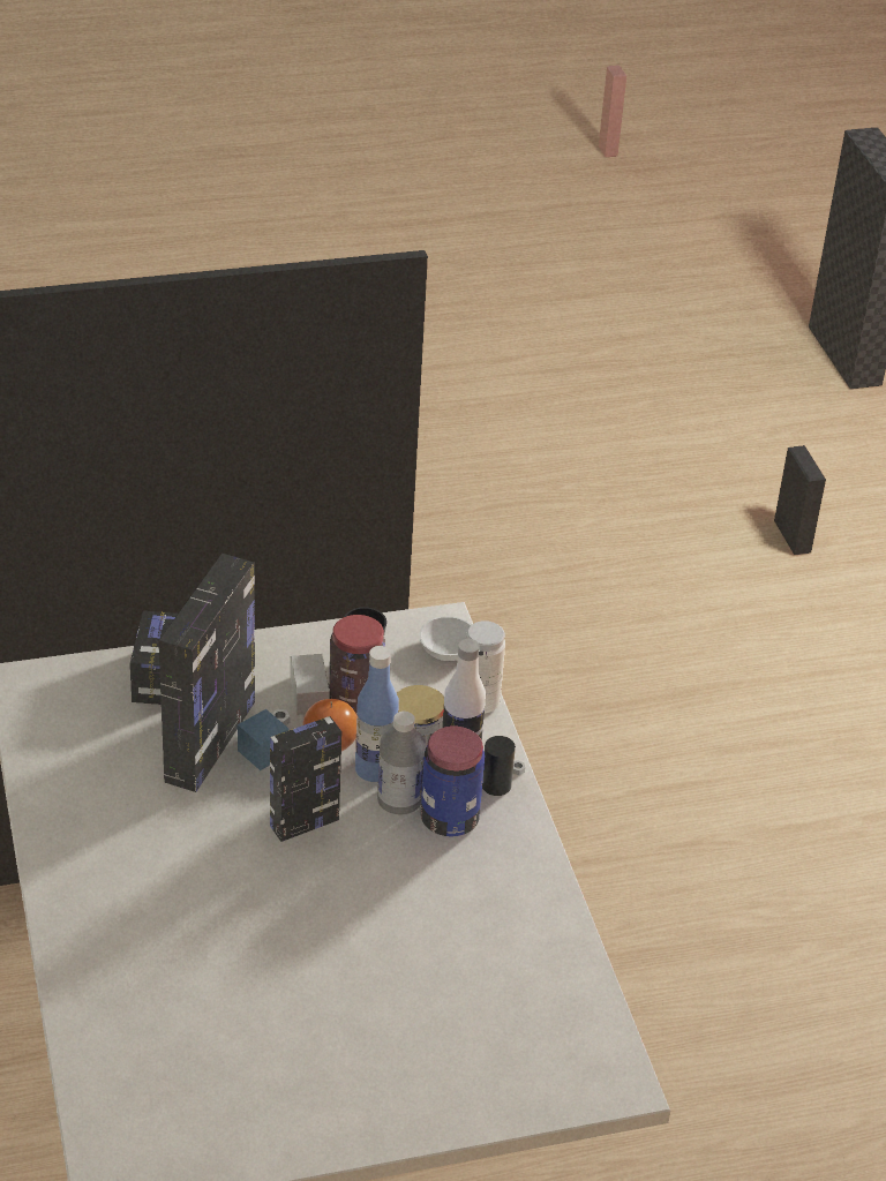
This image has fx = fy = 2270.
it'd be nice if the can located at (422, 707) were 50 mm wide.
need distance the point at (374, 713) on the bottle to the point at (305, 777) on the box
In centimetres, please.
The direct distance between the point at (374, 713) on the bottle and the point at (305, 777) on the box works out to 15 cm.
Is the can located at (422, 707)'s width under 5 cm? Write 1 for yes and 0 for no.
0
